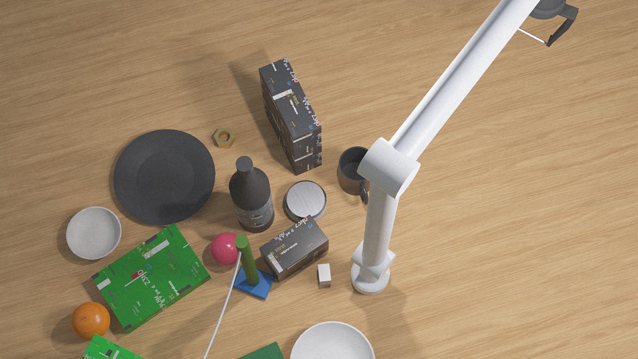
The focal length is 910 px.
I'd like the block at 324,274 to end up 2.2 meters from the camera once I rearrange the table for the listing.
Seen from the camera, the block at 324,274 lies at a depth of 1.8 meters.
